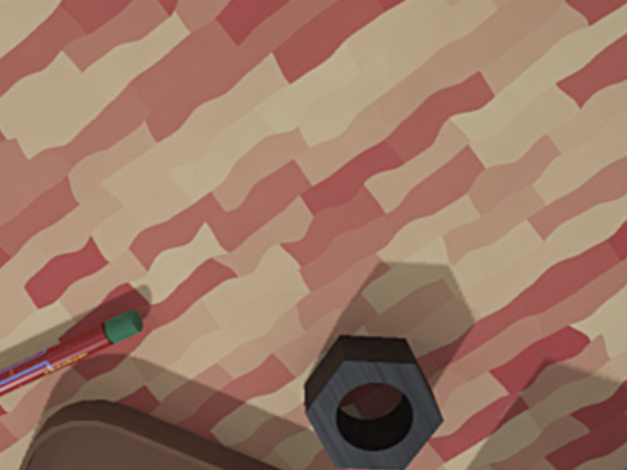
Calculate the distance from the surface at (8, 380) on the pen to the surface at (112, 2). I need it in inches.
5.1 in
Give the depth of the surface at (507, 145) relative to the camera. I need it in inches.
9.6 in
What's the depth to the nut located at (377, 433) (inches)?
10.2 in
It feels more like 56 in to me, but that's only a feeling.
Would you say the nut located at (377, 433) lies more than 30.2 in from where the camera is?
nope
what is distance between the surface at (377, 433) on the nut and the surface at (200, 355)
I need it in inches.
2.6 in
